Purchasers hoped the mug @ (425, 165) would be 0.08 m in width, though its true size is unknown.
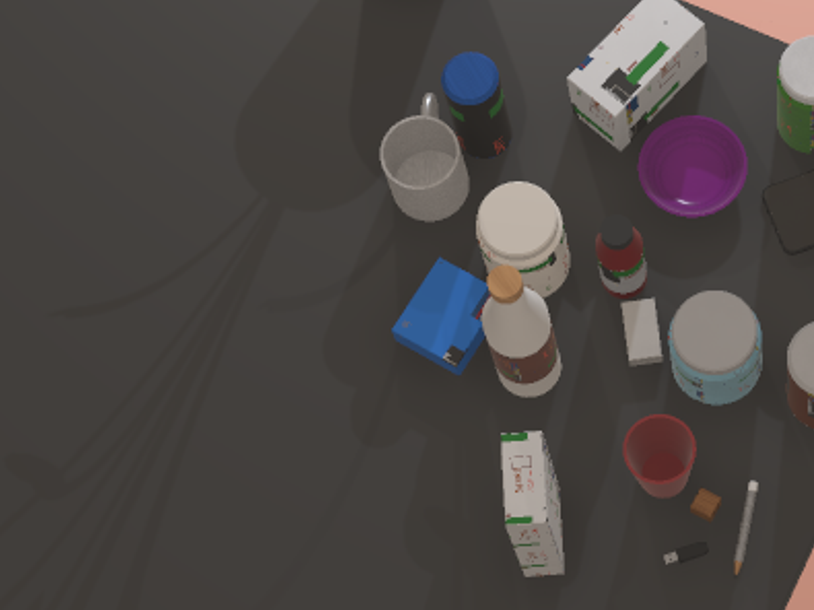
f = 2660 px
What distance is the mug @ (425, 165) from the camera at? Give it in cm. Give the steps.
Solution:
Real size ≈ 7.5 cm
Endpoints: (385, 174), (458, 147)
Apparent size = √((458 - 385)² + (174 - 147)²) = 78 px
Distance from the camera = focal length × real size / apparent size = 2660 × 7.5 / 78 = 255.8 cm
